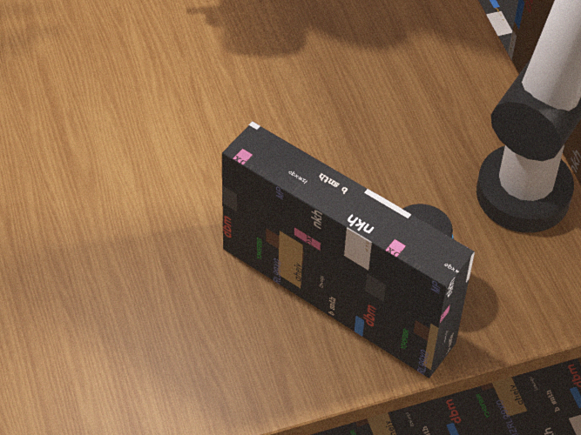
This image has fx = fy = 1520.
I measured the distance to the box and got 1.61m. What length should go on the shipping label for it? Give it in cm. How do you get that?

Depth = 161.0 cm (given)
Endpoints: (222, 171), (460, 320)
Apparent span = √((460 − 222)² + (320 − 171)²) = 281 px
True span = depth × apparent span ÷ focal length = 161.0 × 281 ÷ 1520 = 29.8 cm
